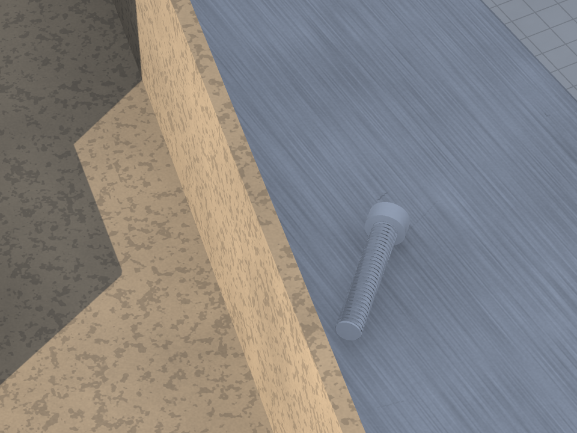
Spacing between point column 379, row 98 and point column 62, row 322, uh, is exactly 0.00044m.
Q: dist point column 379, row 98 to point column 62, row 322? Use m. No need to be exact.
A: That 0.00044m doesn't fit this picture. I'd estimate 0.13m.
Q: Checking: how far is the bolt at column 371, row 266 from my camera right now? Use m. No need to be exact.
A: 0.7m
